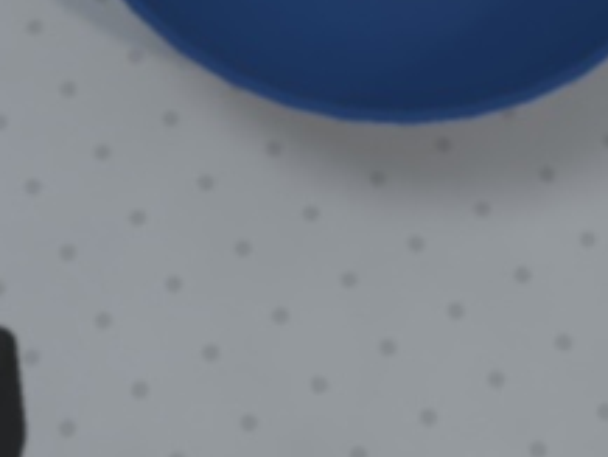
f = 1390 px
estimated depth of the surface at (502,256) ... 32.7 centimeters
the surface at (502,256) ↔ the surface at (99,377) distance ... 9.7 centimeters
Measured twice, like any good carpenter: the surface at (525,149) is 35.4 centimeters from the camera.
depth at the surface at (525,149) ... 35.4 centimeters
